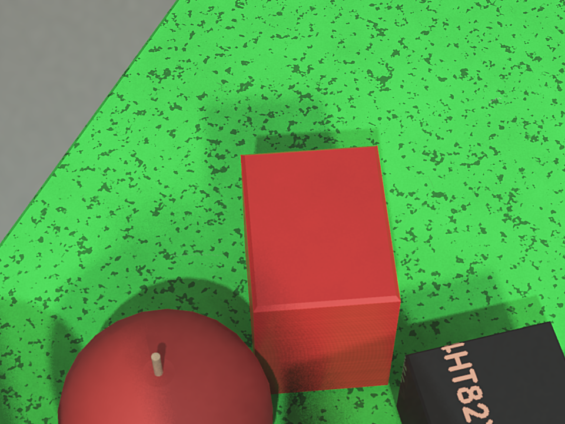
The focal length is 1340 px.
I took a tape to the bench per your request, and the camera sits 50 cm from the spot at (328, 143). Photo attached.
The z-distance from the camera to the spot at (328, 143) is 50 cm.
